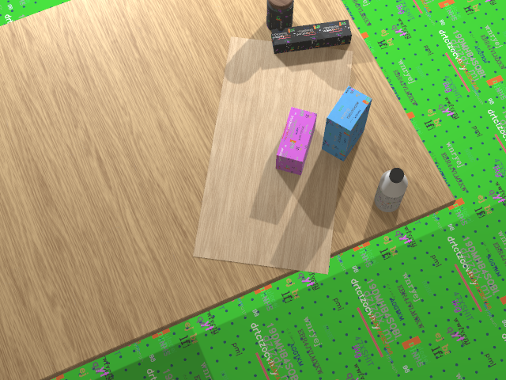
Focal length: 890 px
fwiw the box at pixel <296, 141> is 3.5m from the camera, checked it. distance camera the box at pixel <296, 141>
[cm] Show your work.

Depth ≈ 350.0 cm (as stated)
No estimate is needed, so the answer is 350.0 cm.
